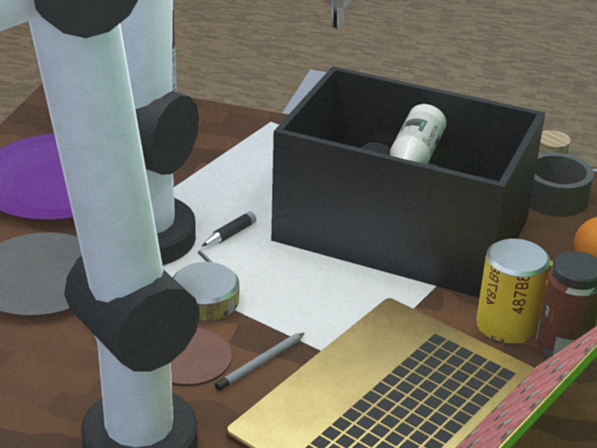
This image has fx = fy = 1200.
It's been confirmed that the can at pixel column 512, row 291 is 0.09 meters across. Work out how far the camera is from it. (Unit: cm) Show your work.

Physical size = 9.0 cm (given)
Edges: (481, 286), (543, 296)
Size in pixels = sqrt((543 - 481)^2 + (296 - 286)^2) = 63 px
Distance from the camera = focal length * physical size / size in pixels = 1200 * 9.0 / 63 = 171.4 cm
